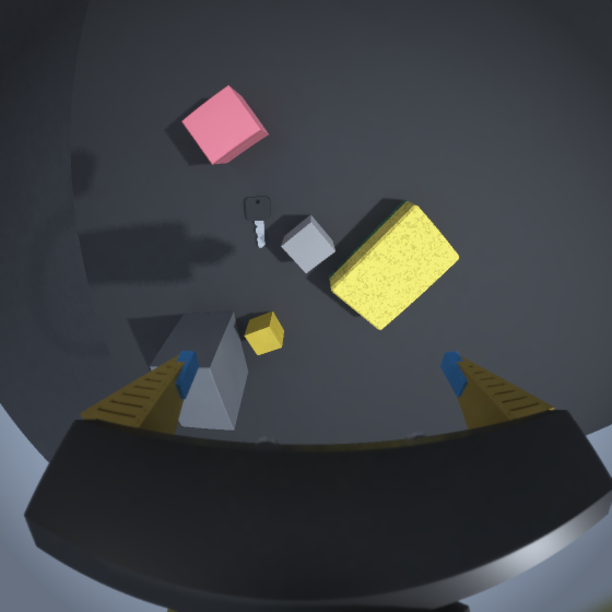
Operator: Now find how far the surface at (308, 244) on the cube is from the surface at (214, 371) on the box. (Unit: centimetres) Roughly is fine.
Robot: 13 cm
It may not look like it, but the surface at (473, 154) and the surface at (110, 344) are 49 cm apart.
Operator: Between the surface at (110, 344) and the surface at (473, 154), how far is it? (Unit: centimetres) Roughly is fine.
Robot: 49 cm
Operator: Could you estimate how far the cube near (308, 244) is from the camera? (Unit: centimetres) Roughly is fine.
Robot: 22 cm
